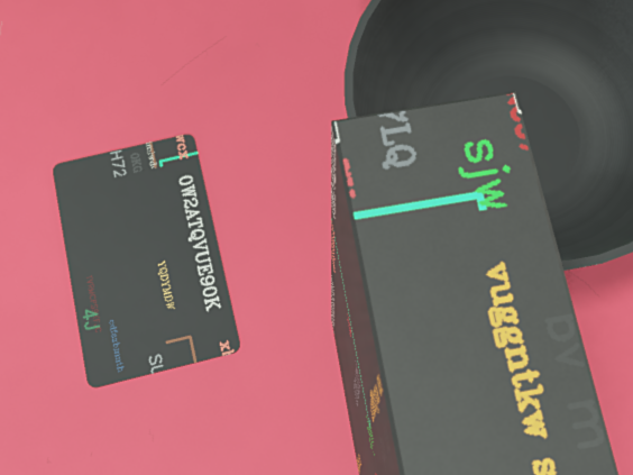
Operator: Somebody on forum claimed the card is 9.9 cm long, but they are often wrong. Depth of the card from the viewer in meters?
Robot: 0.36
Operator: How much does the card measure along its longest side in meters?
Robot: 0.086
